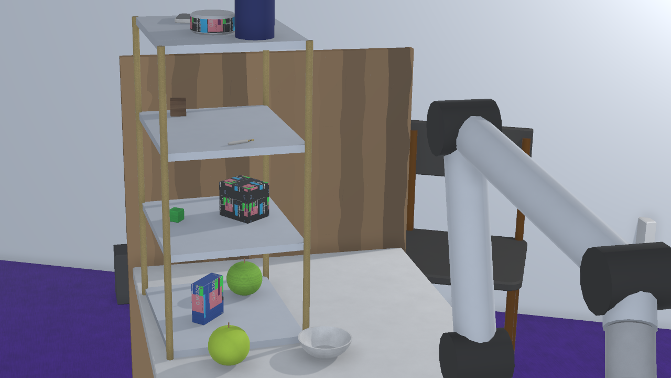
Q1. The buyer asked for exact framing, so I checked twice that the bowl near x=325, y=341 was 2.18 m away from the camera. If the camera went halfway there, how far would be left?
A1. That would be 1.09 m.

